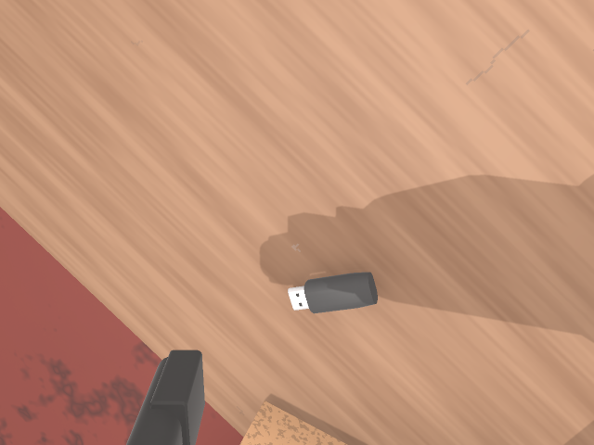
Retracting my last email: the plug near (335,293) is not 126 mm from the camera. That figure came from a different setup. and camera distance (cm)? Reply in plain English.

Looks like 17.7 cm.

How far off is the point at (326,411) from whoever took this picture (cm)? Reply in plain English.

20.4 cm, roughly.

